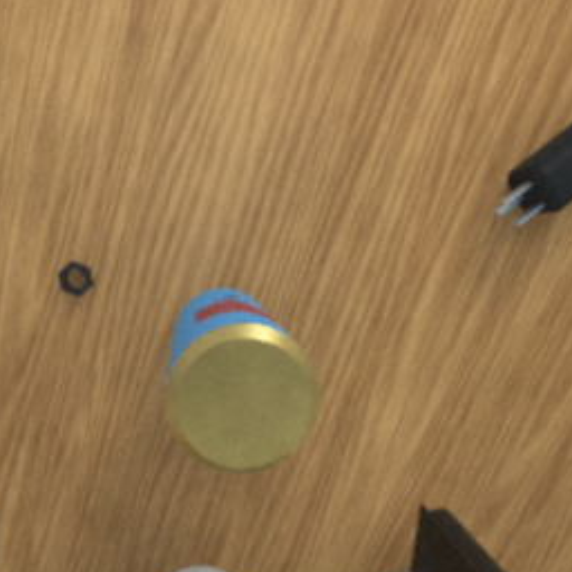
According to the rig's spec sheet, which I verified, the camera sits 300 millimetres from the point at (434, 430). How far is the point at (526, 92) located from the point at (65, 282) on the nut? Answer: 229 millimetres
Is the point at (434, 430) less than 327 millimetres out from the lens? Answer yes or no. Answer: yes
